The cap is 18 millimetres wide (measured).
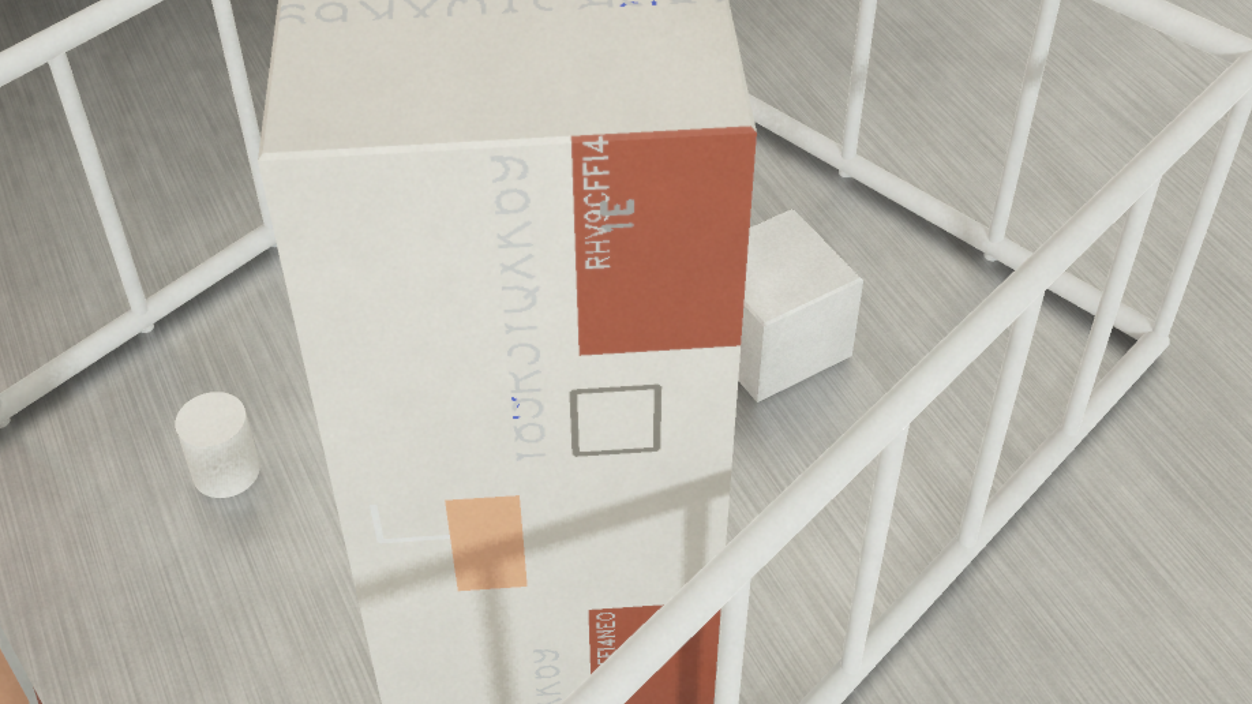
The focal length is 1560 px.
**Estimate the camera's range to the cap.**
412 millimetres

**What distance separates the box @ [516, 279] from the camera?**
264 millimetres

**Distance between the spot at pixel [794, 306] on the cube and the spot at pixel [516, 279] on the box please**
178 millimetres

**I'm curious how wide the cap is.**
18 millimetres

